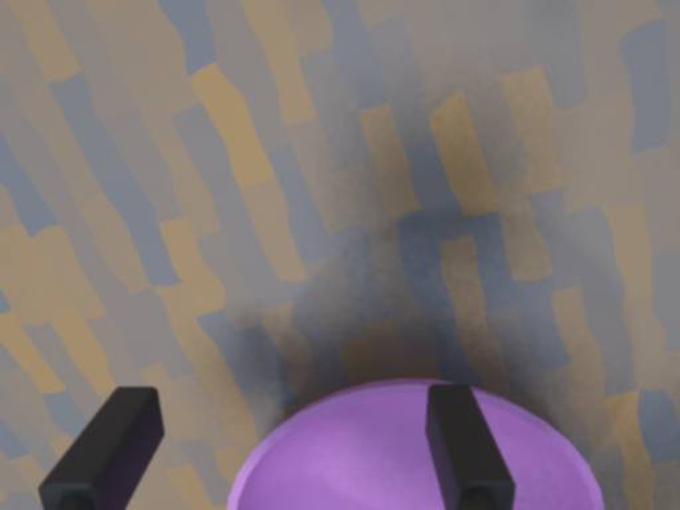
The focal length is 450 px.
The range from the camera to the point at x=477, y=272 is 5.7 in.
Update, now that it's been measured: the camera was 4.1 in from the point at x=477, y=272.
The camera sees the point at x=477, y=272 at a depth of 4.1 in.
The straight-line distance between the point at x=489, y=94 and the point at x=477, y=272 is 1.5 in.
